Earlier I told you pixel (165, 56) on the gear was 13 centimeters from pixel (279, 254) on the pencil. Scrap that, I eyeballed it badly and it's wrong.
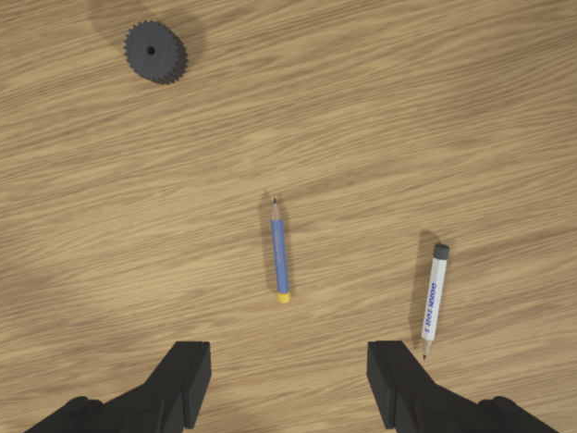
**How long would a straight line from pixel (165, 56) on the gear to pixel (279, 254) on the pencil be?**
approx. 15.7 centimeters

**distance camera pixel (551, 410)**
approx. 30.1 centimeters

